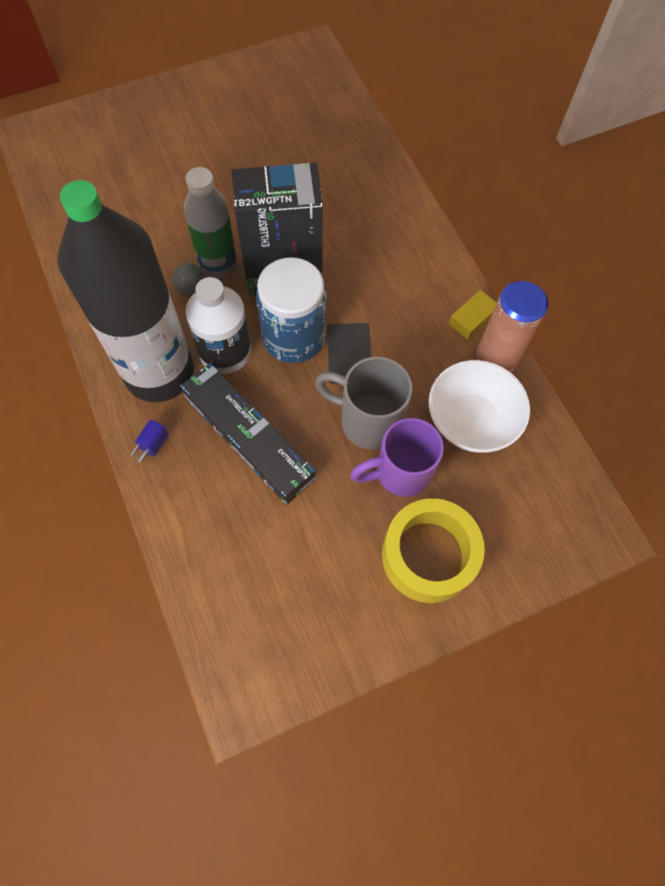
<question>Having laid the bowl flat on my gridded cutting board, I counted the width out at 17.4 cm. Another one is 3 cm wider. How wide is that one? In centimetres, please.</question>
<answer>20.4</answer>
